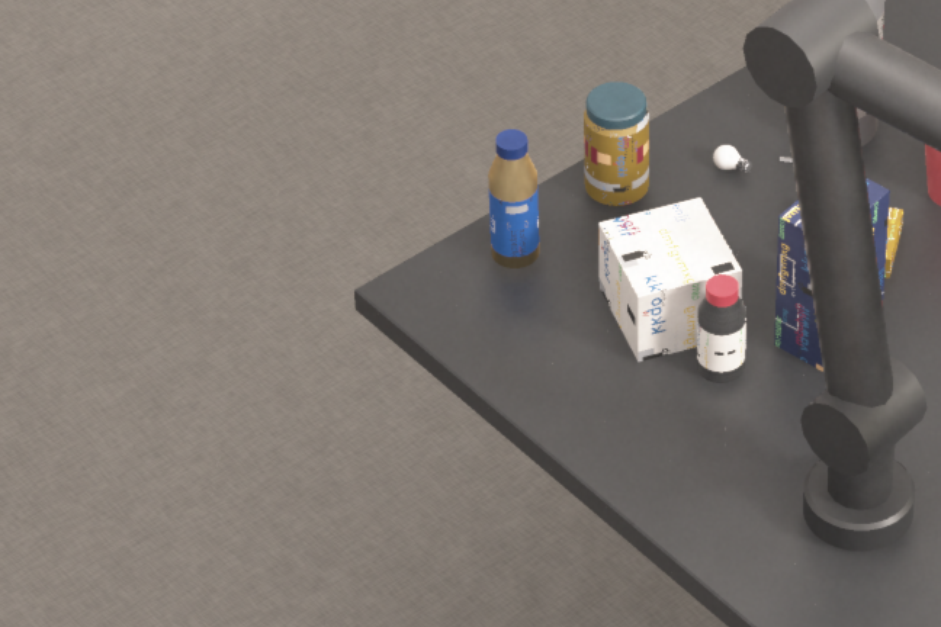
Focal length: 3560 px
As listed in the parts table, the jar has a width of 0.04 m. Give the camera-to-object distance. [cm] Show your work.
Physical size ≈ 4.0 cm (given)
Endpoints: (584, 143), (648, 143)
Size in the image = 648 - 584 = 64 px
Depth = focal length · physical size / size in the image = 3560 · 4.0 / 64 = 222.5 cm
